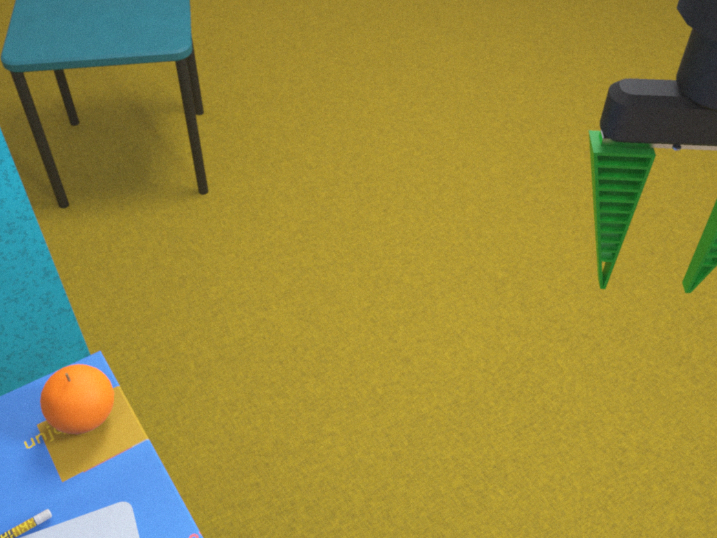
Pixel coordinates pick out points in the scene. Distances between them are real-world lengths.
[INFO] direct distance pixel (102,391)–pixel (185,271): 130.6 cm.
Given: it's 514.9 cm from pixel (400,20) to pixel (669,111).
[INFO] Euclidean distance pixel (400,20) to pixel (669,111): 514.9 cm.
